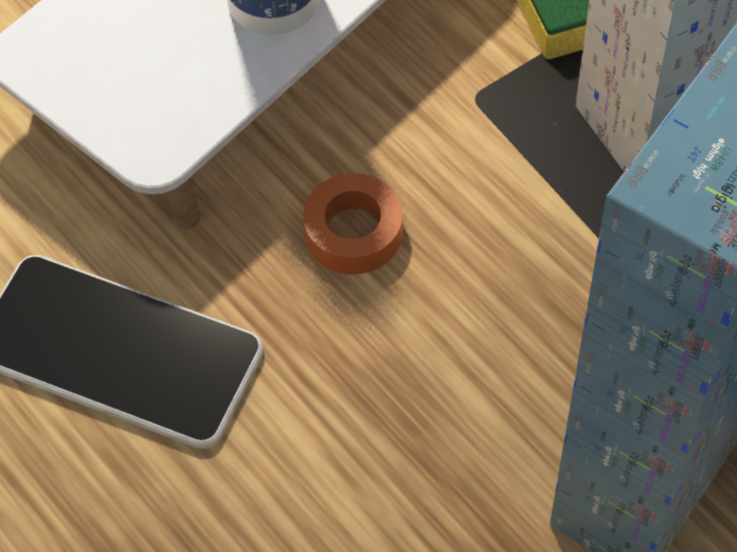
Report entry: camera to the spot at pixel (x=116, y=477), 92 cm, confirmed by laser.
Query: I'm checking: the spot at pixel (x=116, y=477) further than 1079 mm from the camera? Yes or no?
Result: No
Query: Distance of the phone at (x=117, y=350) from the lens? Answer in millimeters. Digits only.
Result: 949
